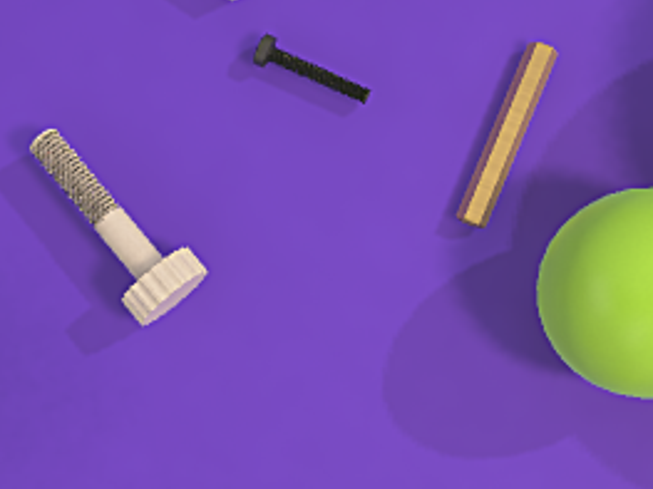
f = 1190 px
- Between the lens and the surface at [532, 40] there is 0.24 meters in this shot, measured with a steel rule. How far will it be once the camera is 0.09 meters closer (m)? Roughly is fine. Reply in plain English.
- It works out to 0.15 meters.
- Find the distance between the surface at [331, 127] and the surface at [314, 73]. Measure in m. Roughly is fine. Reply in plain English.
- The vector from the surface at [331, 127] to the surface at [314, 73] has a length of 0.01 meters.
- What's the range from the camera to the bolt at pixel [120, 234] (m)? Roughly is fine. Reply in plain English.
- The distance between the lens and the bolt at pixel [120, 234] is 0.23 meters.
